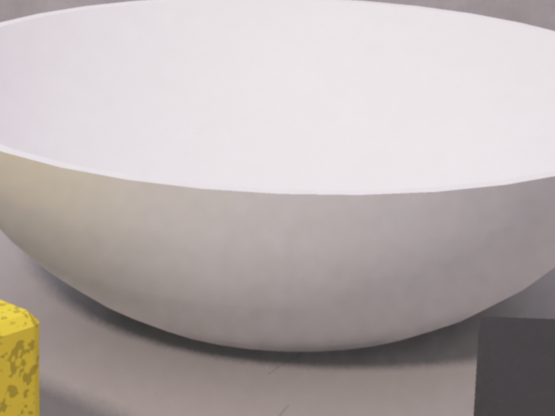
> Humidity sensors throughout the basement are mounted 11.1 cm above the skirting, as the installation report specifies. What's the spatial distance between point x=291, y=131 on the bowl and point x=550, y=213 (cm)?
approximately 15 cm
